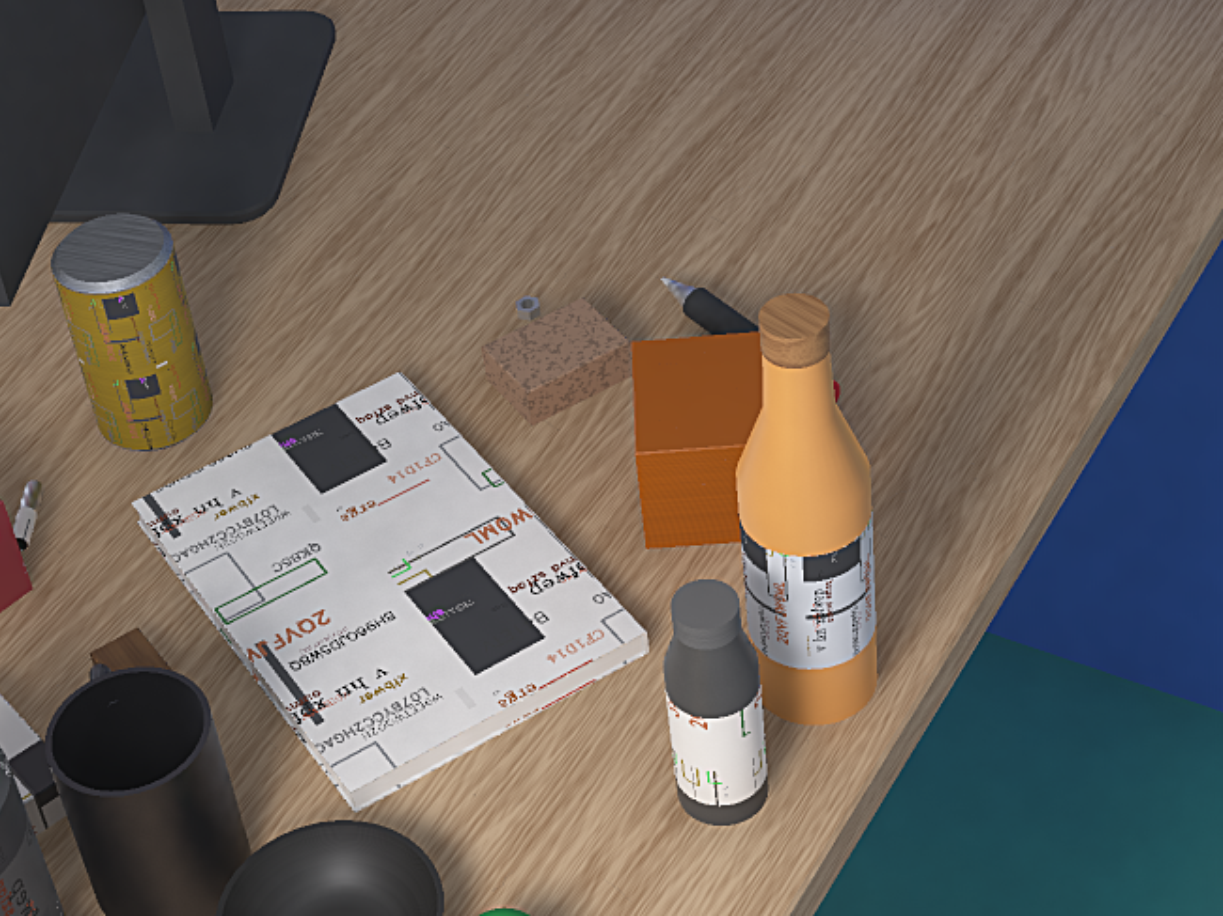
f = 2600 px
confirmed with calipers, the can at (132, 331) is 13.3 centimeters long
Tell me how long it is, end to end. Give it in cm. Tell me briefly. The longest visible dimension of the can at (132, 331) is 13.3 centimeters.
